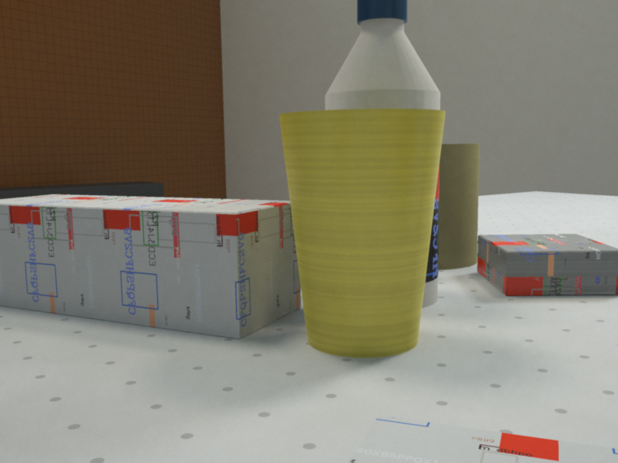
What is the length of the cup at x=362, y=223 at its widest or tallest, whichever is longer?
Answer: about 11.2 cm
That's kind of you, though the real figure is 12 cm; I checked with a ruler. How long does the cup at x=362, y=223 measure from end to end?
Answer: 12 cm
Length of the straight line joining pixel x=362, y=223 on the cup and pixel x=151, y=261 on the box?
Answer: about 13.5 cm
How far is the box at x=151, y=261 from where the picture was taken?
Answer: about 36.2 cm
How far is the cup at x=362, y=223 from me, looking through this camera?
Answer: about 29.5 cm
